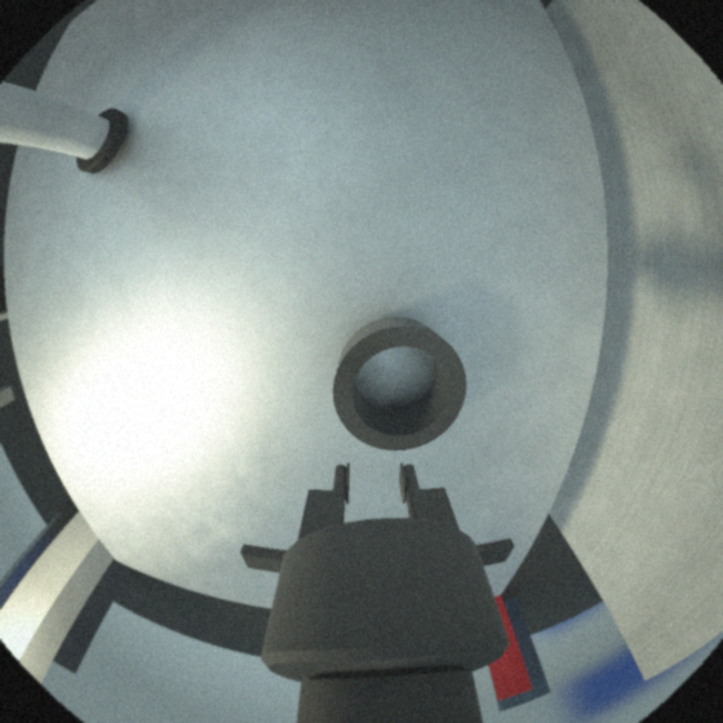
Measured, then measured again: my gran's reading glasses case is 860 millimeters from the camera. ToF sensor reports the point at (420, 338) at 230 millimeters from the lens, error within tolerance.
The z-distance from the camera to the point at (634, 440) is 409 millimeters.
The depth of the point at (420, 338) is 230 millimeters.
